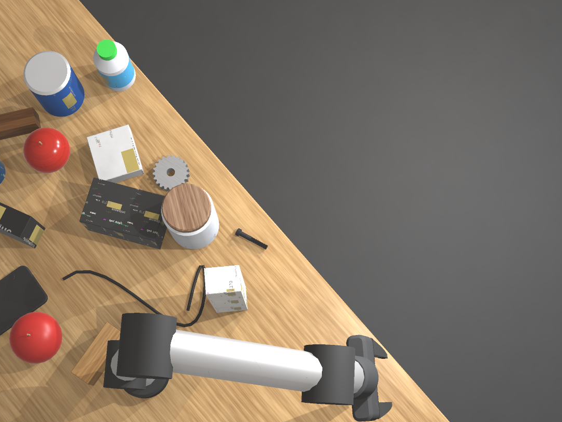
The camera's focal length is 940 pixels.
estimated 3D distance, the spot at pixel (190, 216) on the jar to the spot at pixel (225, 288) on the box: 6 in
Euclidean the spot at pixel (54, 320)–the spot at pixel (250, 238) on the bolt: 13 in
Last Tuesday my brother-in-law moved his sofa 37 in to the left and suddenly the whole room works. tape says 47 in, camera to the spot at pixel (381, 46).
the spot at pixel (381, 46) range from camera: 47 in
